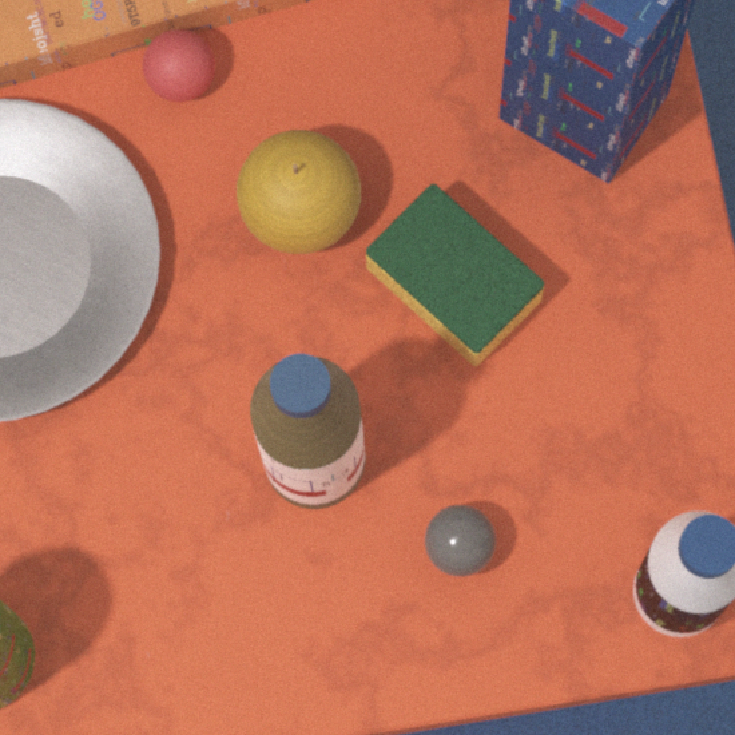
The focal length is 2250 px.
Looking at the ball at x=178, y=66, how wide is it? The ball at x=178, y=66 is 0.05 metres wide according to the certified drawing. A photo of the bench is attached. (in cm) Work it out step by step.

Real size ≈ 5.0 cm (given)
There's nothing to calculate: the width is 5.0 cm.
